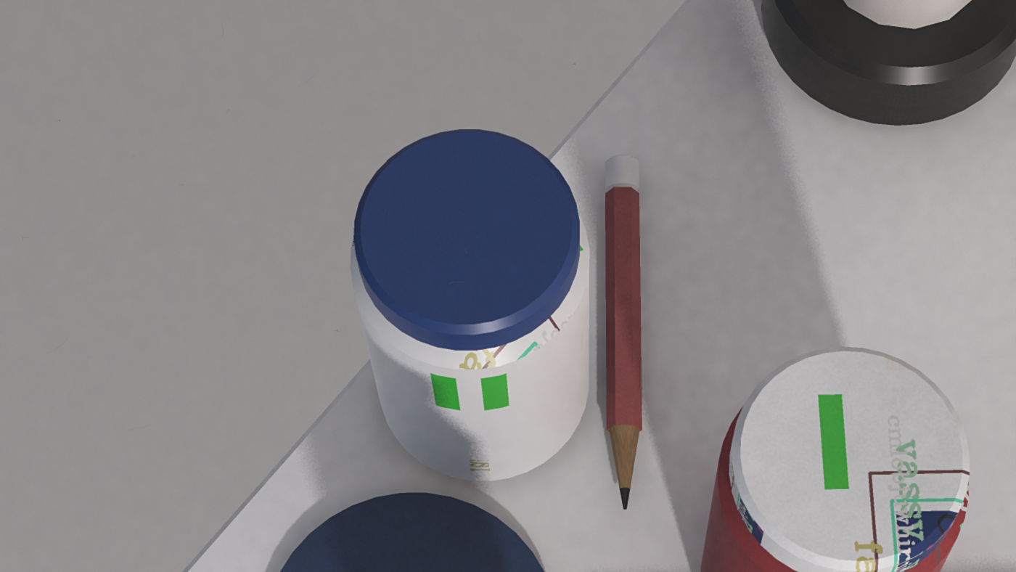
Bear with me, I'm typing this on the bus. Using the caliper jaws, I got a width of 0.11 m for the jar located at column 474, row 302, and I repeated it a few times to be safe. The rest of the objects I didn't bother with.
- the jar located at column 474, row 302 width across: 0.11 m
